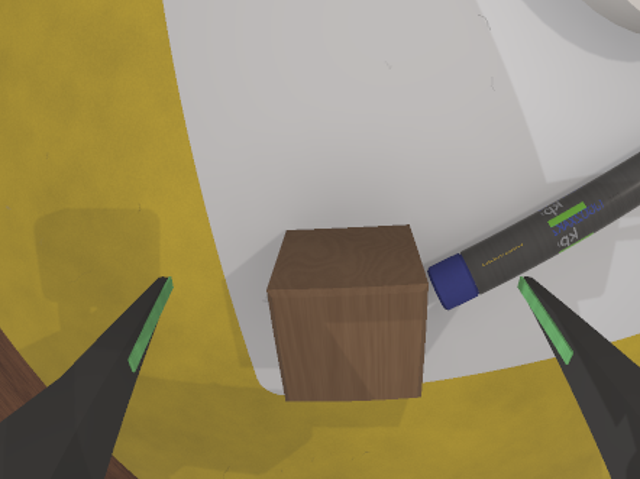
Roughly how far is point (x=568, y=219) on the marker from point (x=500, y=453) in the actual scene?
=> ~14.3 centimetres
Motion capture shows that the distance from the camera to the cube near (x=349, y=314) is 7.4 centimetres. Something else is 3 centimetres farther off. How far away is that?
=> 10.4 centimetres
